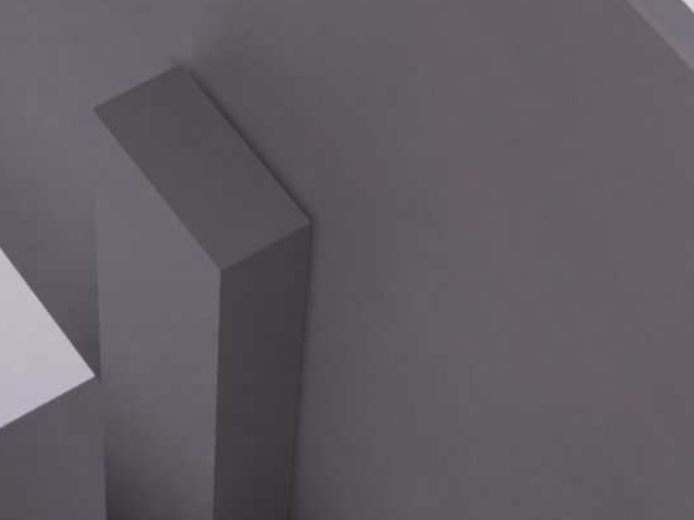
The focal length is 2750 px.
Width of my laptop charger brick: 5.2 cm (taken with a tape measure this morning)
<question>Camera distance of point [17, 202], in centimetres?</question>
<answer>83</answer>
